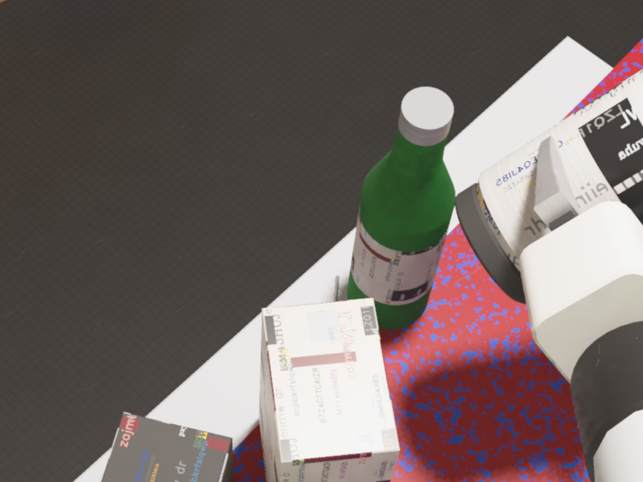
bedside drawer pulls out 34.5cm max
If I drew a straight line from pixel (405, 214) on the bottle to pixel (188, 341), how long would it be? 116.1cm
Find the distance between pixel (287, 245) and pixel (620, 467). 152.5cm
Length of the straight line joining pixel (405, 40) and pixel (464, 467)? 144.4cm
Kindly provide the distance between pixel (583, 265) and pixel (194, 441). 32.3cm
